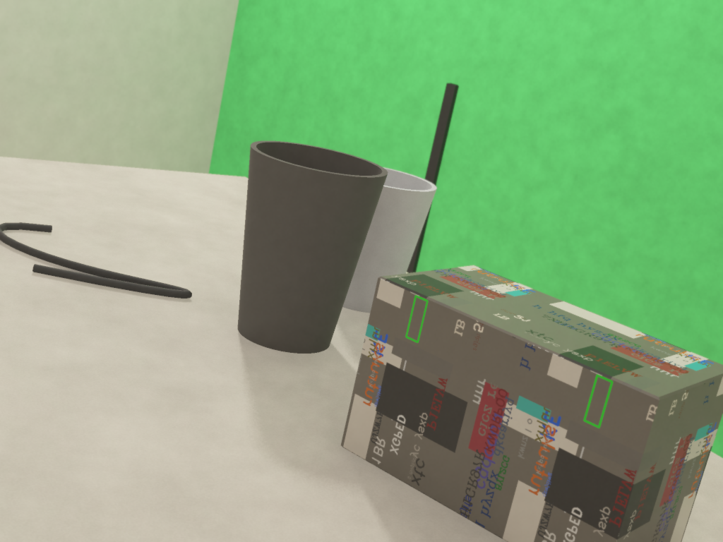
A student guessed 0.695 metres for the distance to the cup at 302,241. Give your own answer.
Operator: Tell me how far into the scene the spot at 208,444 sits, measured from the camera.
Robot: 0.449 metres.
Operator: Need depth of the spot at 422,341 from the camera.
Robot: 0.441 metres.
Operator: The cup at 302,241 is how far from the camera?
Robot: 0.55 metres.
